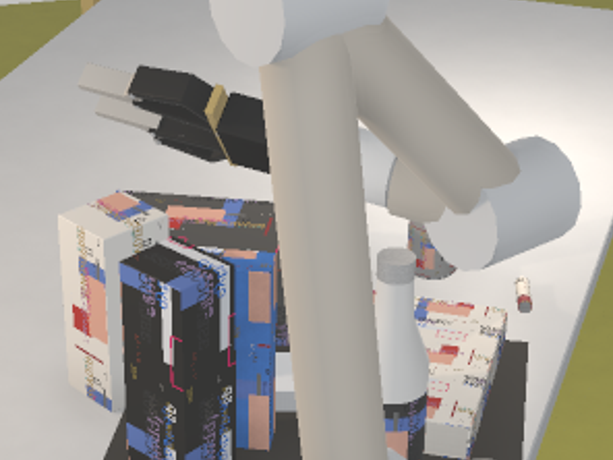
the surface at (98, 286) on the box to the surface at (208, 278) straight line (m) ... 0.16
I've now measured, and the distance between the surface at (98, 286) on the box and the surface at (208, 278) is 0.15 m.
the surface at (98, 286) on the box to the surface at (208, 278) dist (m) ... 0.15
